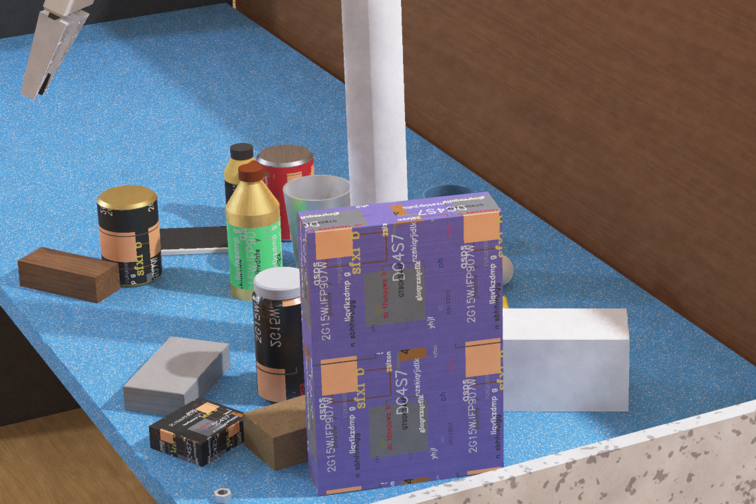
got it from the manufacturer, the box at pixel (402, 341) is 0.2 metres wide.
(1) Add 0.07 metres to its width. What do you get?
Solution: 0.27 metres
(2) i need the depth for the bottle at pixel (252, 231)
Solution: 2.66 metres
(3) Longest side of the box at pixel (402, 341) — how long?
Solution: 0.3 metres
